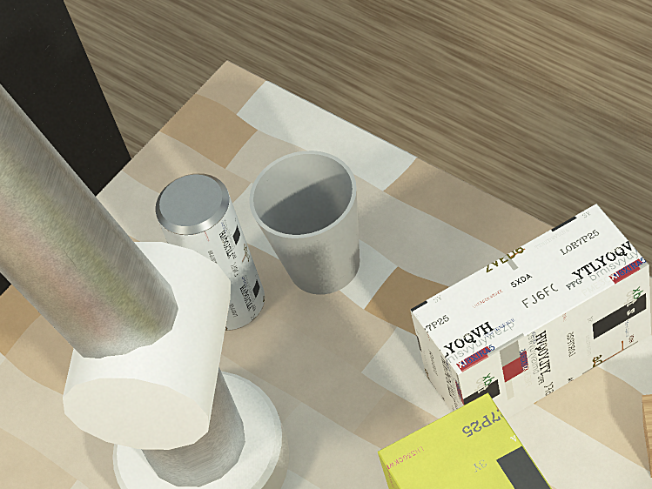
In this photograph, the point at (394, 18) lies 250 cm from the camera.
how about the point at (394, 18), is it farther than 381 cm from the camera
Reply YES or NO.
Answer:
NO
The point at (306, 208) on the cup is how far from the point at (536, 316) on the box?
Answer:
It comes to 23 cm.
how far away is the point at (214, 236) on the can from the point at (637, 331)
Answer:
Straight line: 31 cm.
